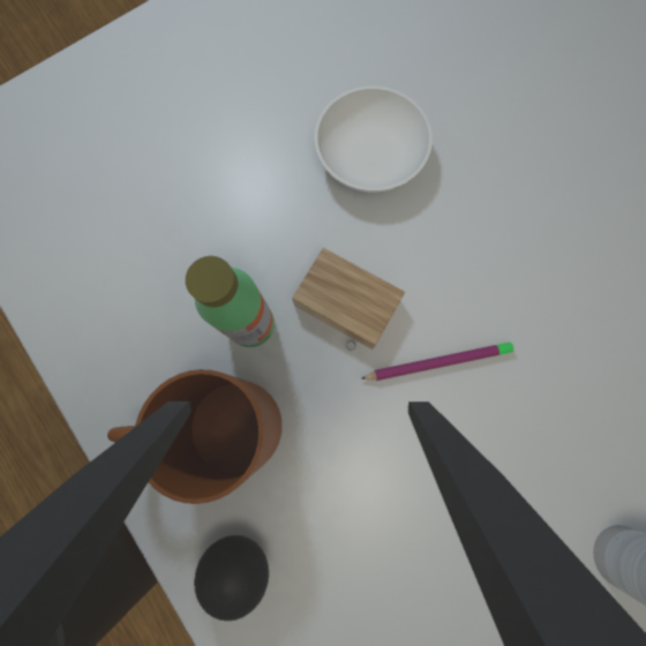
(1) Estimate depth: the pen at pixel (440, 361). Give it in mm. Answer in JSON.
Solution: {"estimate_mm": 368}
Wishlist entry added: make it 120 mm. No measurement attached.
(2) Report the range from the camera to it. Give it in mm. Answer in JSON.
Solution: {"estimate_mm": 368}
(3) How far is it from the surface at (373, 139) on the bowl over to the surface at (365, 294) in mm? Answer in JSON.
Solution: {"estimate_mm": 174}
